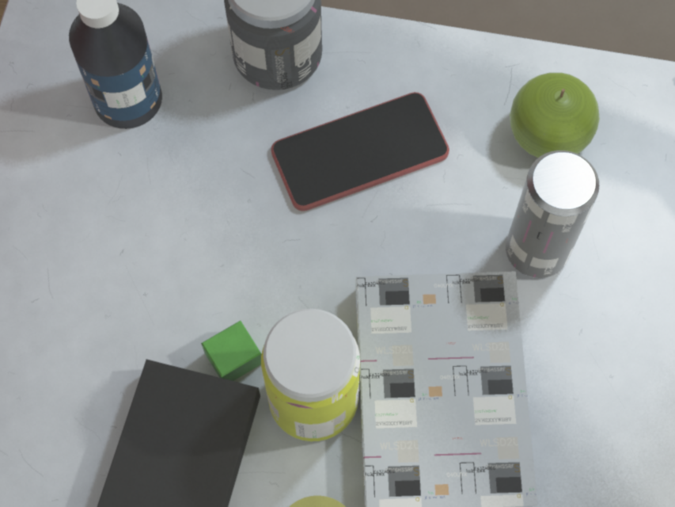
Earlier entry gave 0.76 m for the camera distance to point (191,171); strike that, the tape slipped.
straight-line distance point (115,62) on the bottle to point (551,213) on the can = 0.36 m
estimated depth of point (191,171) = 1.04 m
